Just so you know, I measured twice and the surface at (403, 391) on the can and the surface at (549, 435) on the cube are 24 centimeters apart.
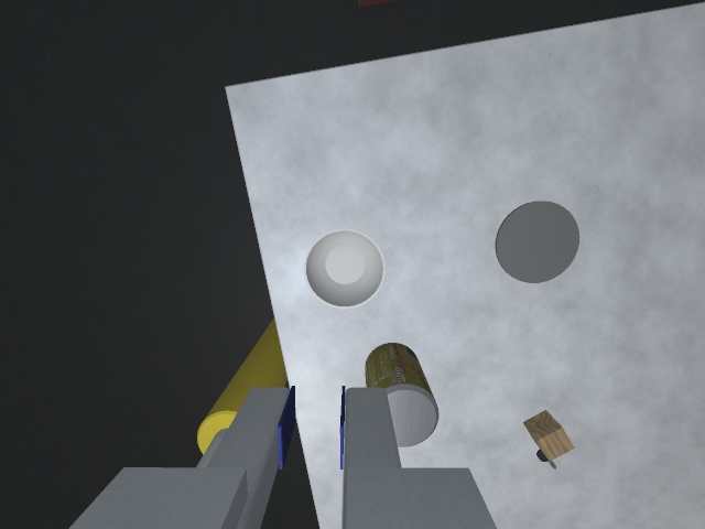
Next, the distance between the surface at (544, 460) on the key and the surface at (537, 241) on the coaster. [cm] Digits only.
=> 31.6
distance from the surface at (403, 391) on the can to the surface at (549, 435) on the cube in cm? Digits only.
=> 24
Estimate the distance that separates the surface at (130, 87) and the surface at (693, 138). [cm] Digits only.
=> 148
